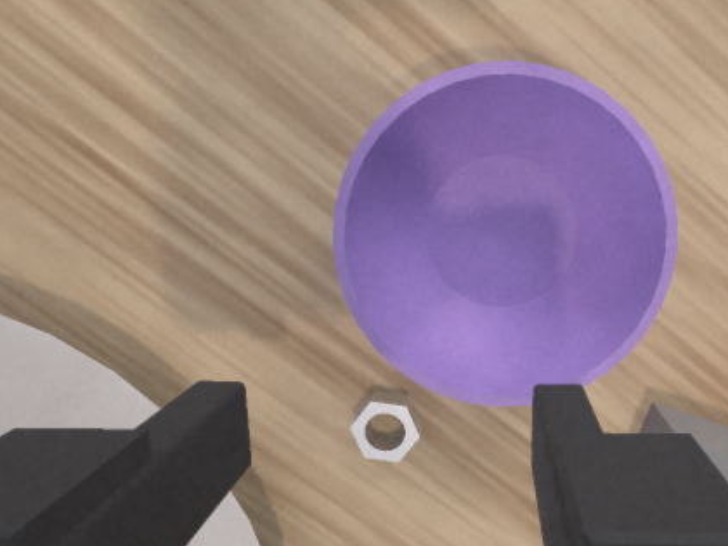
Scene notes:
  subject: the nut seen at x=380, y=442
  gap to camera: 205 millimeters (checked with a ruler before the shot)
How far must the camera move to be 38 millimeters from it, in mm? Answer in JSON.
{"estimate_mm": 167}
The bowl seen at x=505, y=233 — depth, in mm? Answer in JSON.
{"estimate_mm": 188}
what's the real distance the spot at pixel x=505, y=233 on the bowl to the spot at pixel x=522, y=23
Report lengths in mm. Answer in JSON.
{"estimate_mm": 60}
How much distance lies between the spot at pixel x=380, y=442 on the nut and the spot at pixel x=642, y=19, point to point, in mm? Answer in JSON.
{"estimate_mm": 152}
